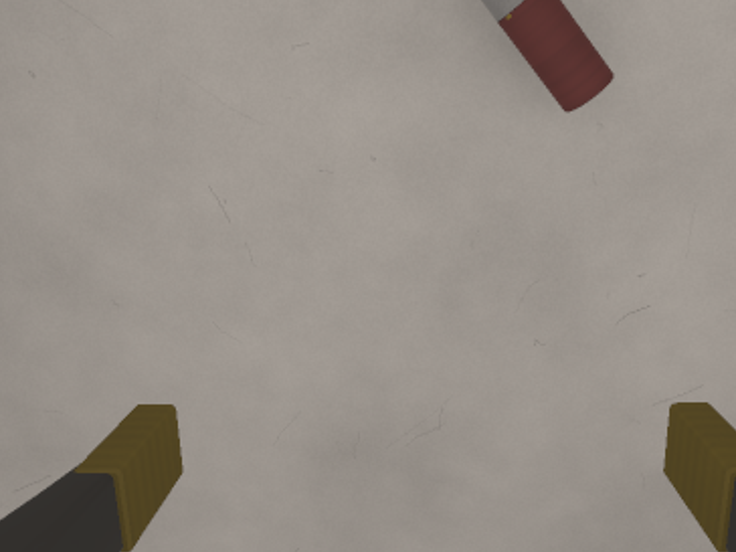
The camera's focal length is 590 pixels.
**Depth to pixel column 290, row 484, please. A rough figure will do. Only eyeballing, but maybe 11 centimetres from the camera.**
20 centimetres from the camera.

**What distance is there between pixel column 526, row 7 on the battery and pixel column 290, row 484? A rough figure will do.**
About 16 centimetres apart.

